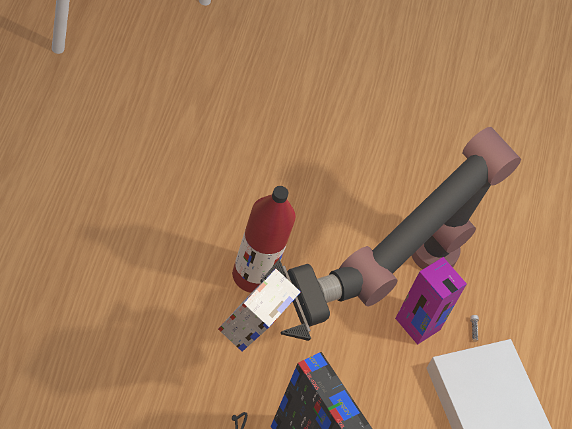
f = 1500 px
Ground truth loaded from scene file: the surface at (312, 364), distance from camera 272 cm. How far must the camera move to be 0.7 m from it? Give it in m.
2.02 m
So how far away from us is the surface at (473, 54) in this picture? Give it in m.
3.58 m
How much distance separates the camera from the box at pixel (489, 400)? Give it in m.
3.01 m
